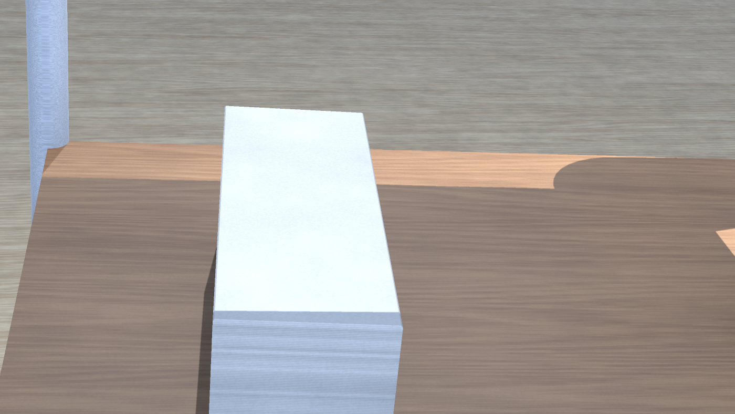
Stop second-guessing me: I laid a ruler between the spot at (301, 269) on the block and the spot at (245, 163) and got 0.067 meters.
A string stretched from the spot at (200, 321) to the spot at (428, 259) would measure 0.09 meters.
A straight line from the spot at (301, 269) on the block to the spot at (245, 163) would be 0.067 meters long.
